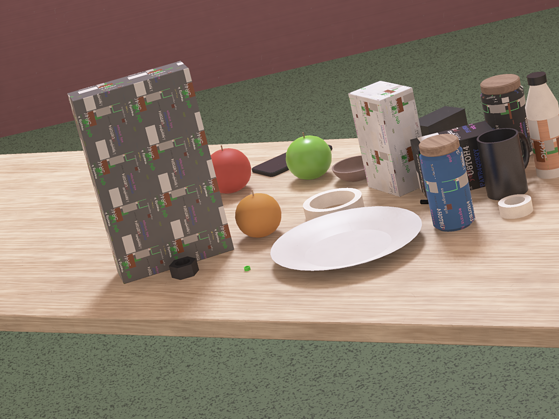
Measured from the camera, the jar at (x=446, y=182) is 2.29 m away.
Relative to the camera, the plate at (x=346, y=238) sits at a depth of 2.38 m.
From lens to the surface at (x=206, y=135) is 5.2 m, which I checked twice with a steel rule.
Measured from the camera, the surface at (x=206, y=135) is 5.2 m away.
